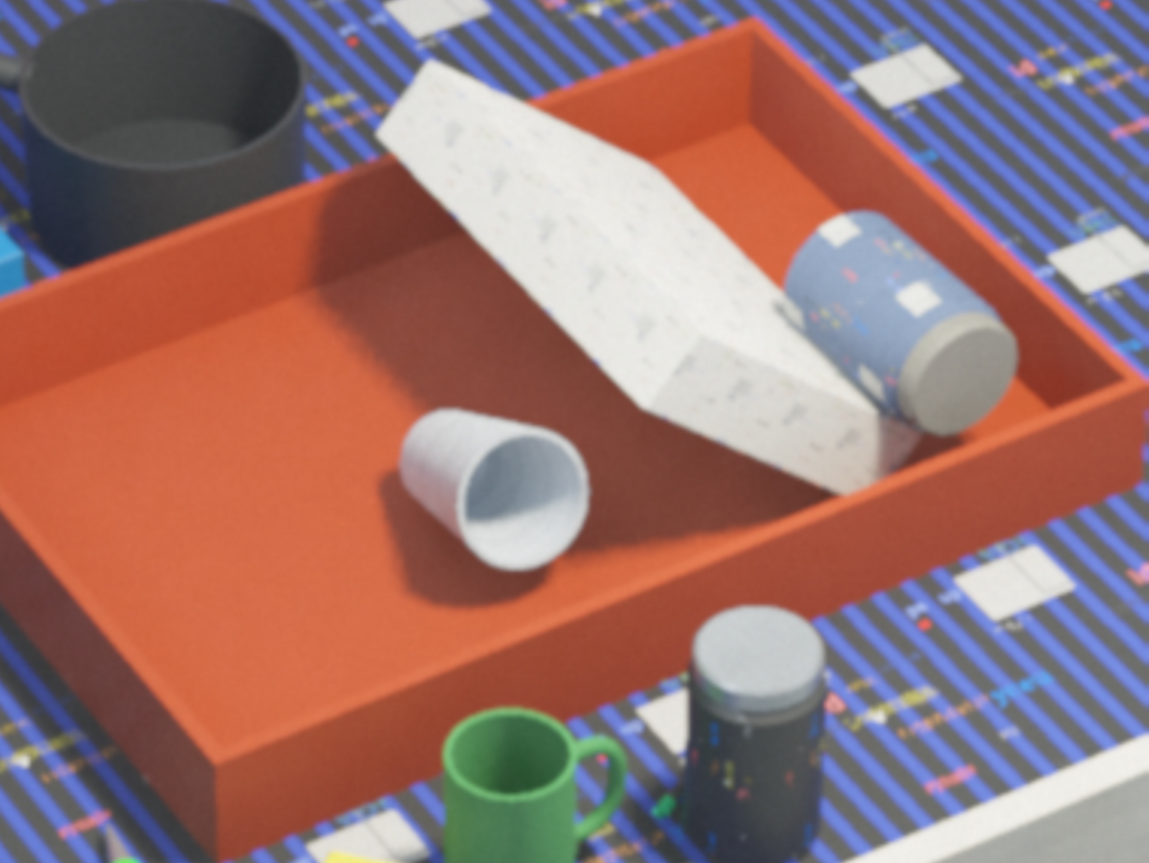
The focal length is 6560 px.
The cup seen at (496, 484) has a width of 0.3 ft.
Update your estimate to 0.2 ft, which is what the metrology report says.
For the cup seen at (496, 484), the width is 0.2 ft.
